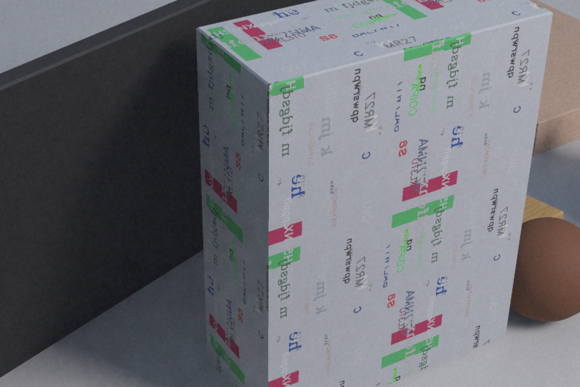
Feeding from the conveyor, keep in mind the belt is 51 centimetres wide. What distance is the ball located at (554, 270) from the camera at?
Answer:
59 centimetres
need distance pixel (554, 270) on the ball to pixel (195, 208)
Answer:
20 centimetres
